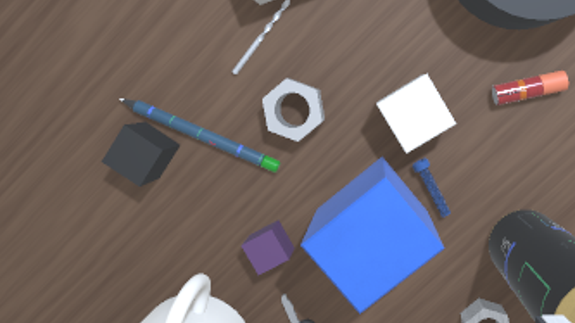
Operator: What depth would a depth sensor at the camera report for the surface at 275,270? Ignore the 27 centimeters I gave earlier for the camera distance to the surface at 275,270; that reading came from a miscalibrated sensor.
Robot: 37 centimeters
